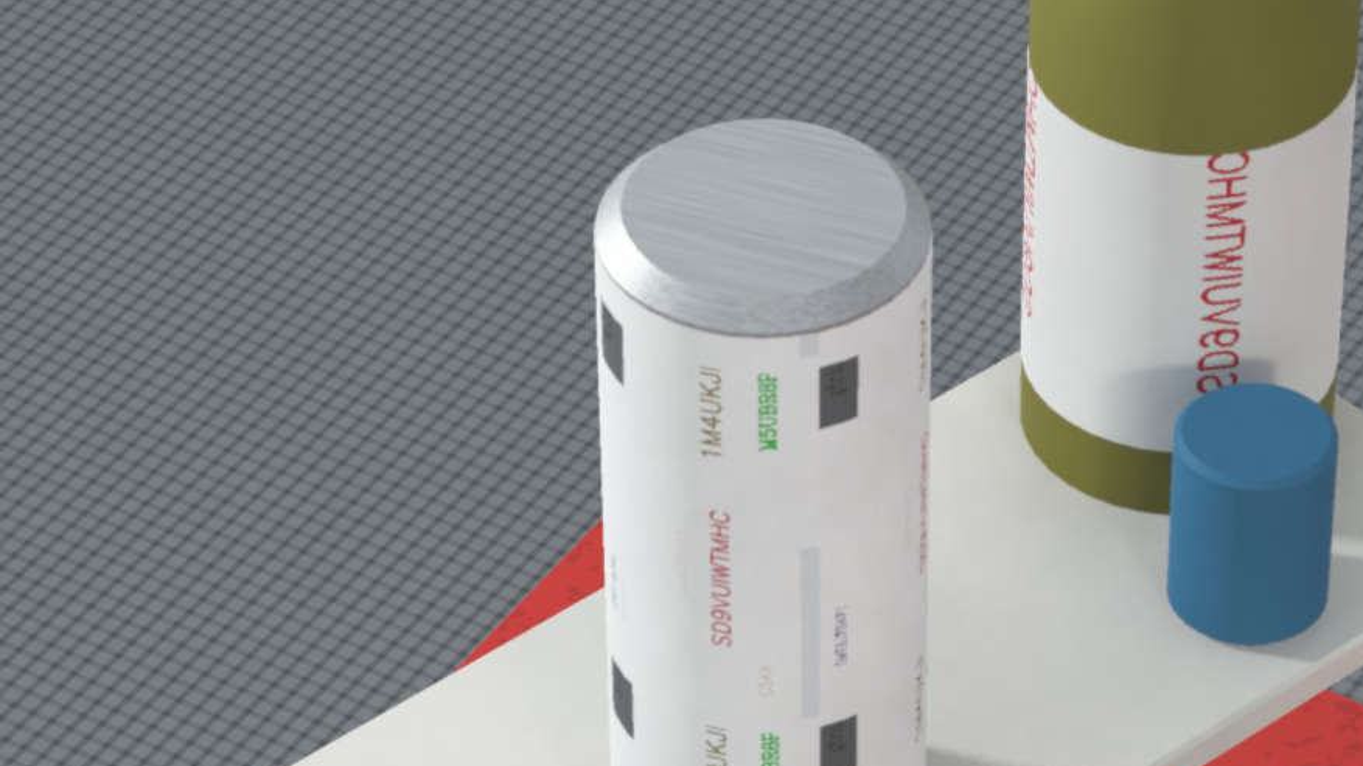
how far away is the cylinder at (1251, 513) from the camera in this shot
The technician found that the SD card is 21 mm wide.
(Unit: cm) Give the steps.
True size ≈ 2.8 cm
Edge pixels: (1171, 510), (1333, 517)
Size in pixels = √((1333 - 1171)² + (517 - 510)²) = 162 px
Focal length ≈ 6490 px
Distance = focal length · true size / size in pixels = 6490 · 2.8 / 162 = 112.2 cm
